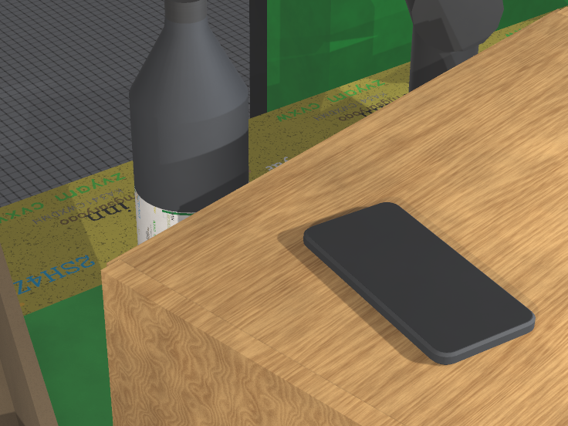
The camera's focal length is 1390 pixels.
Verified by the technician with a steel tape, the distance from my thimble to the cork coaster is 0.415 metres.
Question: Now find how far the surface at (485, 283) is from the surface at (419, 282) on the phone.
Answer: 0.037 metres.

